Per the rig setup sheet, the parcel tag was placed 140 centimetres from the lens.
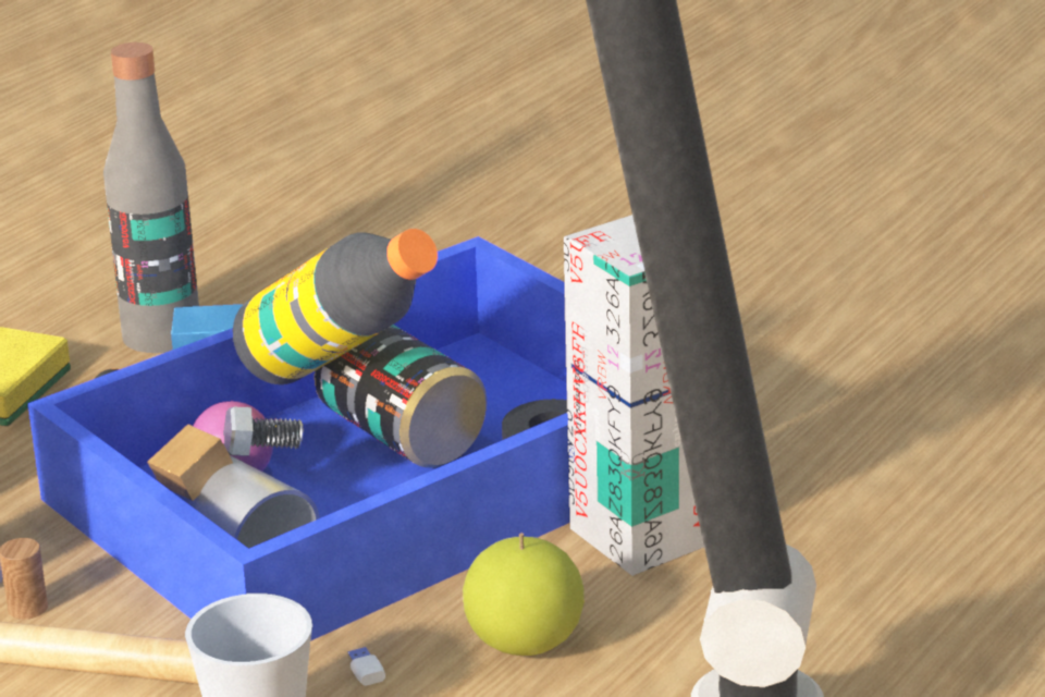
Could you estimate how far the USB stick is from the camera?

158 centimetres

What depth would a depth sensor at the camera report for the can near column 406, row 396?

176 centimetres

